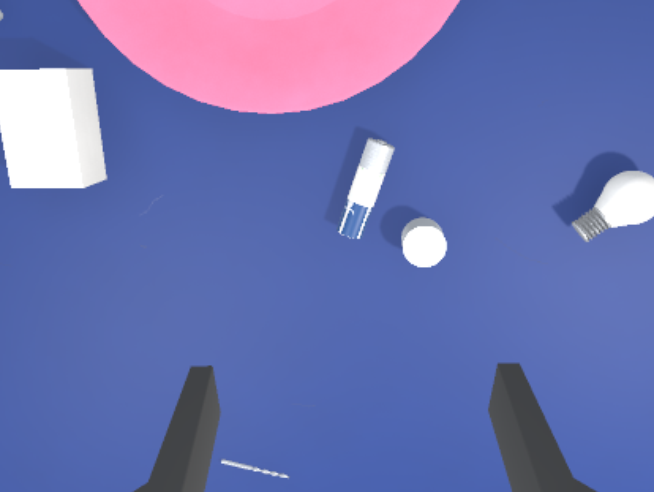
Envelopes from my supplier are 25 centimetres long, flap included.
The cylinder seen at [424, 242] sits 36.9 centimetres from the camera.
